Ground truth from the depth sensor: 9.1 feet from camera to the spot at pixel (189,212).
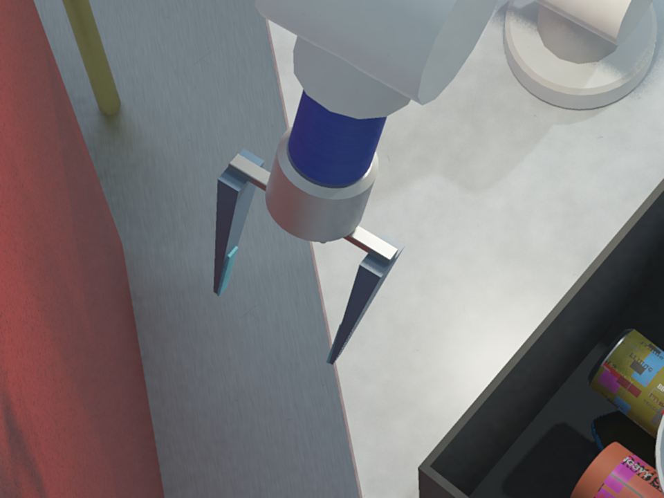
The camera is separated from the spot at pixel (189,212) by 9.1 feet.
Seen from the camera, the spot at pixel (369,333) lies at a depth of 5.9 feet.
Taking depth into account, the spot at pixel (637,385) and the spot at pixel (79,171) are 2.7 feet apart.
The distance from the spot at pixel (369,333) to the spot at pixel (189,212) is 3.3 feet.
